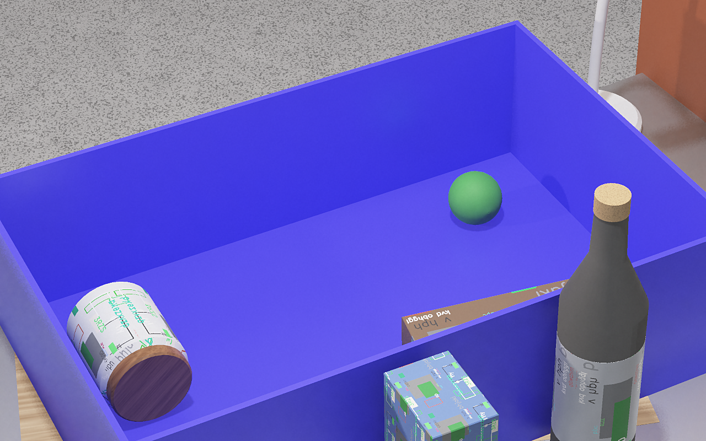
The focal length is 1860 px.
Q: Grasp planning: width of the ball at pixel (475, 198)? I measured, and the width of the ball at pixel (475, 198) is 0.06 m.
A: 0.06 m.
